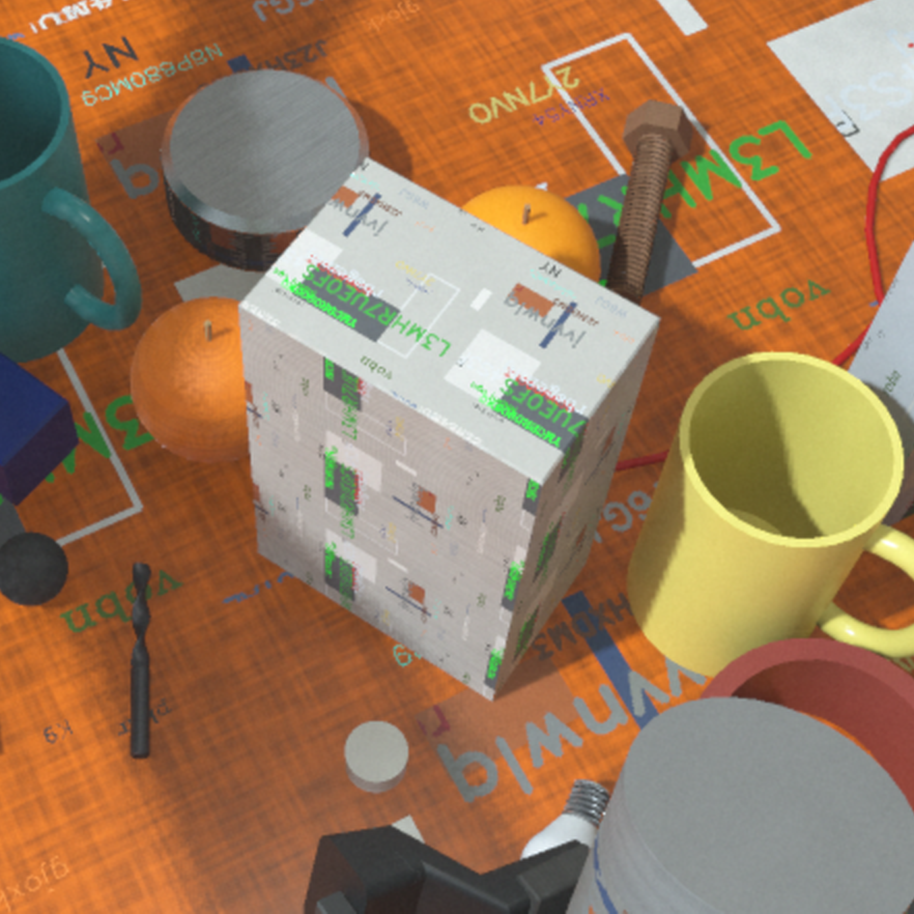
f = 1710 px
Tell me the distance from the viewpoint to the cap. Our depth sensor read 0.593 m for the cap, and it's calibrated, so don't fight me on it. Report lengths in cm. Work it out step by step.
Distance from the camera = 59.3 cm (your figure)
So the depth is 59.3 cm.
